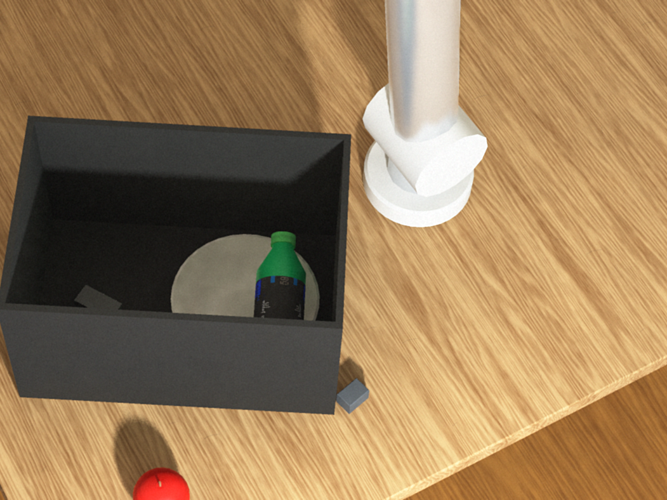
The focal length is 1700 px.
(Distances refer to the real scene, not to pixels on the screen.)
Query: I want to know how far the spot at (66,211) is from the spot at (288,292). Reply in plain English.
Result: The segment joining the spot at (66,211) and the spot at (288,292) has a length of 0.34 meters.
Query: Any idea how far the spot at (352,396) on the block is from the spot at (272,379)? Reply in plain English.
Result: The spot at (352,396) on the block and the spot at (272,379) are 0.12 meters apart.
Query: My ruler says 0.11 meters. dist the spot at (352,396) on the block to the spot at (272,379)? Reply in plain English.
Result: As the crow flies, the spot at (352,396) on the block to the spot at (272,379) is 0.11 meters.
